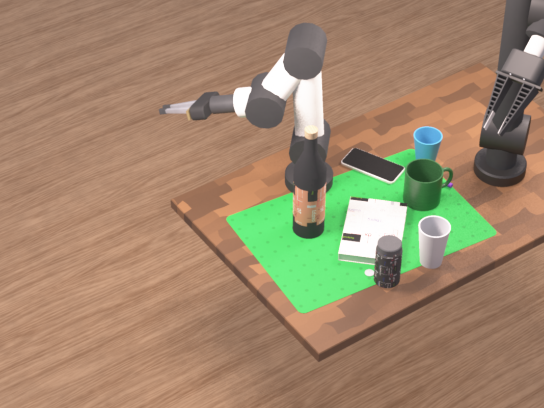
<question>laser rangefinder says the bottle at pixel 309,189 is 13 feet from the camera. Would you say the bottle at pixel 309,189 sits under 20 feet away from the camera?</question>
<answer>yes</answer>
